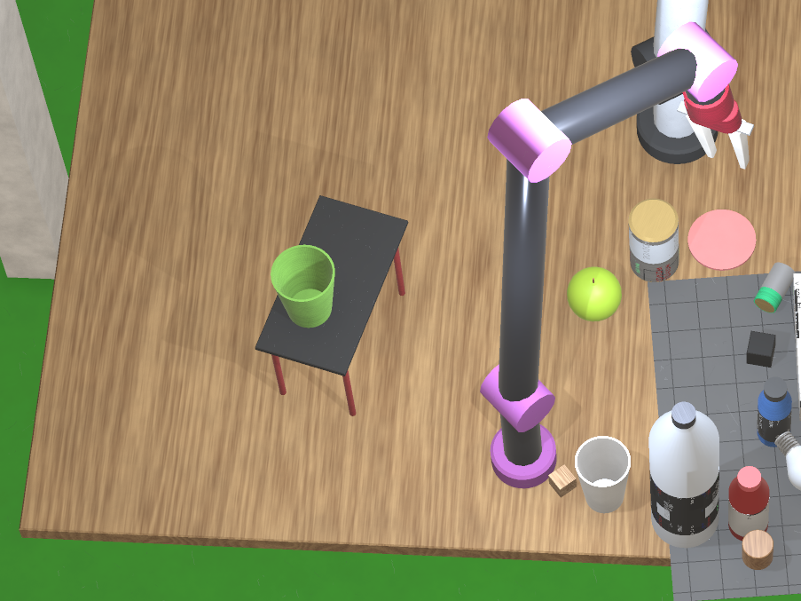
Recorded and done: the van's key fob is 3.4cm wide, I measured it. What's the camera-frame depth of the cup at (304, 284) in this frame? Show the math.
Physical size ≈ 8.0 cm
Edge pixels: (273, 286), (333, 286)
Size in pixels = 333 − 273 = 60 px
Focal length ≈ 3800 px
Depth = focal length × physical size / size in pixels = 3800 × 8.0 / 60 = 506.7 cm
